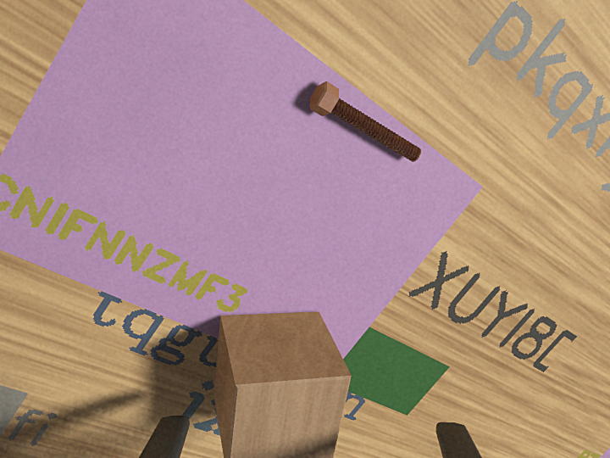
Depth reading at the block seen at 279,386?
Maybe 119 mm.
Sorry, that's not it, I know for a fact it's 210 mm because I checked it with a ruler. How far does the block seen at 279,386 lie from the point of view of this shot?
That's given as 210 mm.
